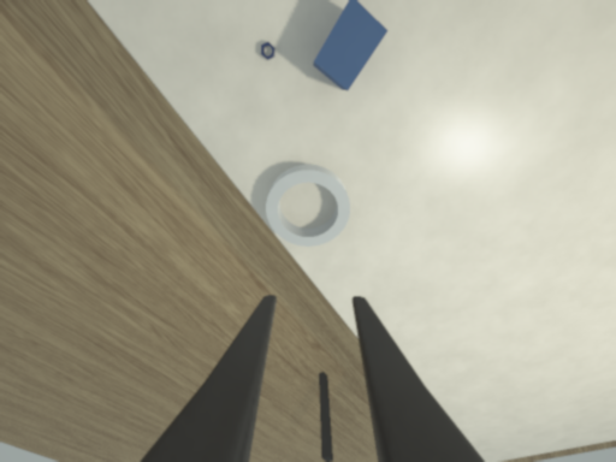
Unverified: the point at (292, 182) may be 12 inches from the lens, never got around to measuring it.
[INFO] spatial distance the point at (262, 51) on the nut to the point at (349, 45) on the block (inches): 3
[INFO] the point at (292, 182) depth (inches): 11
